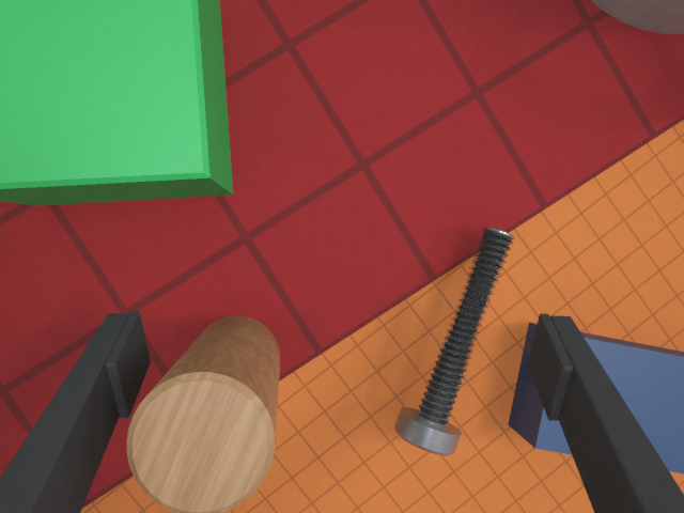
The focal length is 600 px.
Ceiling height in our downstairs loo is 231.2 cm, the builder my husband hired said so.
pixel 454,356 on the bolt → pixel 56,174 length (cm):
11.5
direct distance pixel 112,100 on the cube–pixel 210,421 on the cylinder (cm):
6.7
